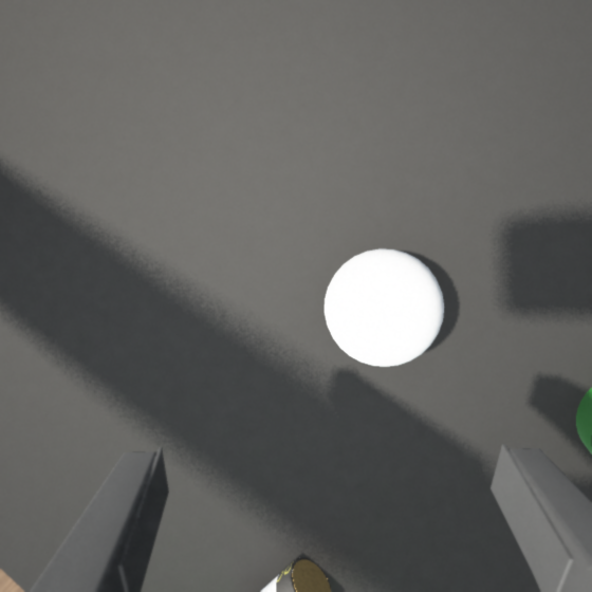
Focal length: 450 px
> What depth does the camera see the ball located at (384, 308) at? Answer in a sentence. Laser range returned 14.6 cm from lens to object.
The depth is 14.6 cm.
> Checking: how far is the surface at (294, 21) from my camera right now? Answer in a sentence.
That's 17 cm.
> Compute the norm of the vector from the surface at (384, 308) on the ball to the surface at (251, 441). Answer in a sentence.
It comes to 10.9 cm.
